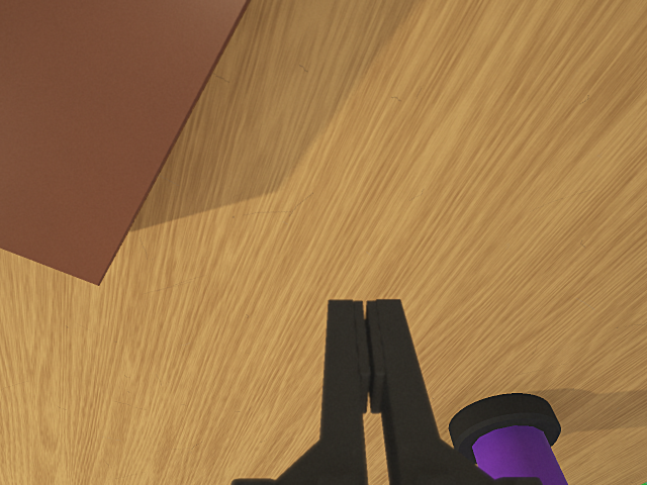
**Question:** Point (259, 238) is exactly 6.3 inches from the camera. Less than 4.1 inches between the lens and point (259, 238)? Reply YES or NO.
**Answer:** NO

